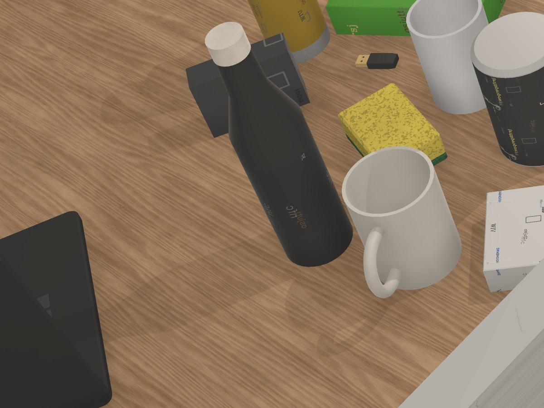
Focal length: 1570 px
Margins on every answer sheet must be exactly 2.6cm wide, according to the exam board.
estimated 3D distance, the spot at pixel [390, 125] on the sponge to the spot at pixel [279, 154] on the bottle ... 16.3cm
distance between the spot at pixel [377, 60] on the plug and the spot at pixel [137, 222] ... 26.3cm
